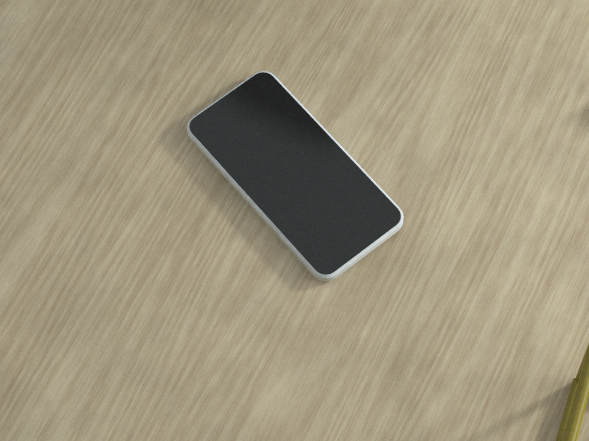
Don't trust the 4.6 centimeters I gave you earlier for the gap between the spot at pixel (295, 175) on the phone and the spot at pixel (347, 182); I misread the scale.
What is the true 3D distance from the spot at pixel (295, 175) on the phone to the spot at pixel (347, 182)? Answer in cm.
roughly 3.6 centimeters
